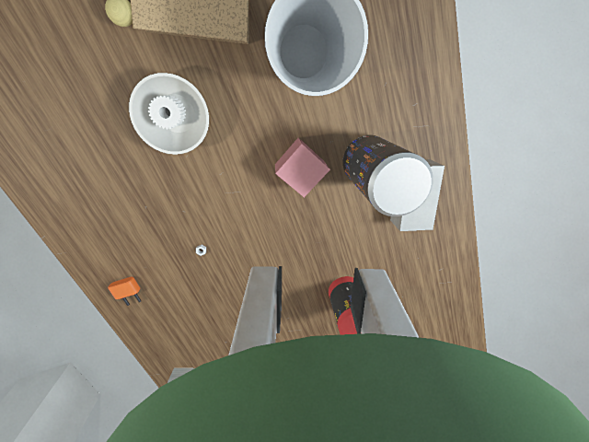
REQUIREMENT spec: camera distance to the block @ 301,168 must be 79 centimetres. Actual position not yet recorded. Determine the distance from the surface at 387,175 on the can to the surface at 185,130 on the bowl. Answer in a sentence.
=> A string stretched from the surface at 387,175 on the can to the surface at 185,130 on the bowl would measure 24.7 centimetres.
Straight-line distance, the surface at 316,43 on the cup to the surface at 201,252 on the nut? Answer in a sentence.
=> Measured point to point, the surface at 316,43 on the cup and the surface at 201,252 on the nut are 31.1 centimetres apart.
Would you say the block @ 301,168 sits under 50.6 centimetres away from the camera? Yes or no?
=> yes
